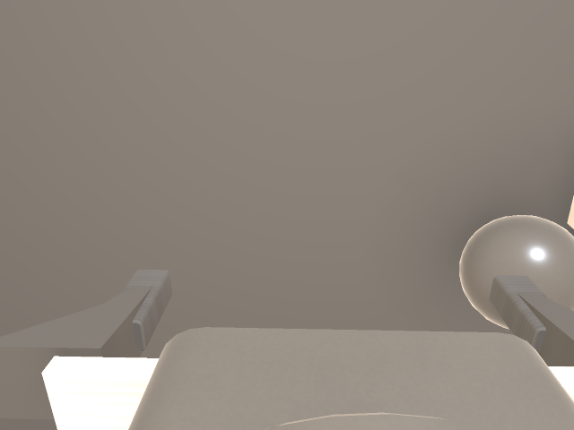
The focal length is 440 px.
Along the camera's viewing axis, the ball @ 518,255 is 14 cm out.
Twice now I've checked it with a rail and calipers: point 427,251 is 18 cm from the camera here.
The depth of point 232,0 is 14 cm.
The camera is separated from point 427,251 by 18 cm.
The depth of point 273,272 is 19 cm.
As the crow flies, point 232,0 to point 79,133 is 8 cm.
